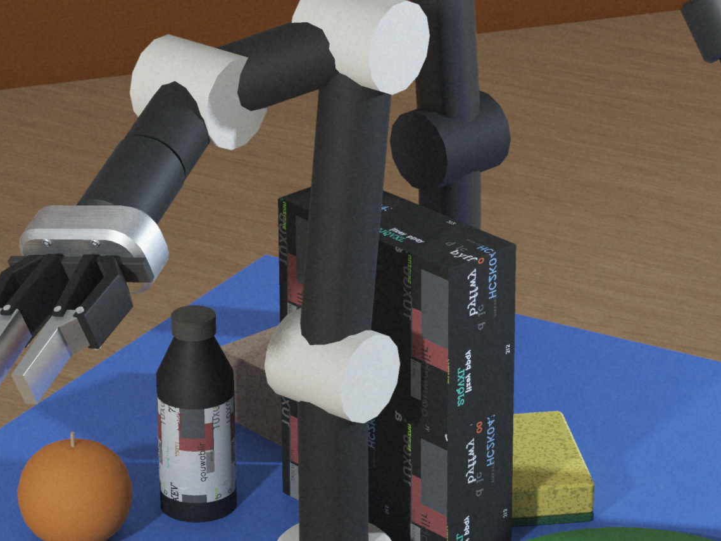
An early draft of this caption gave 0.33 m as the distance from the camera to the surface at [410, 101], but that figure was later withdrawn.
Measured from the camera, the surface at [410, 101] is 5.19 m away.
